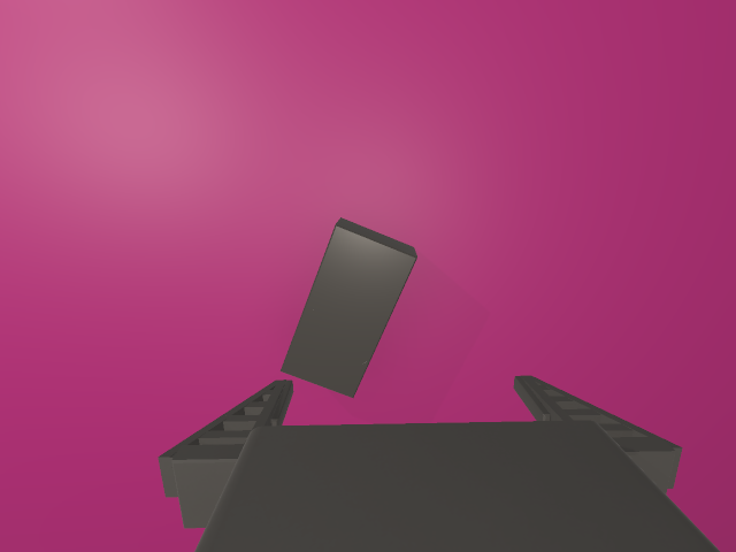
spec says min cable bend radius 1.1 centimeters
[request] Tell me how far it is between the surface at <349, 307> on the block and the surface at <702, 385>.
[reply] 24.9 centimeters
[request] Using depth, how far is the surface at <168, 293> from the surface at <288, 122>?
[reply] 13.8 centimeters
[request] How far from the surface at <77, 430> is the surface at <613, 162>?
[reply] 41.6 centimeters
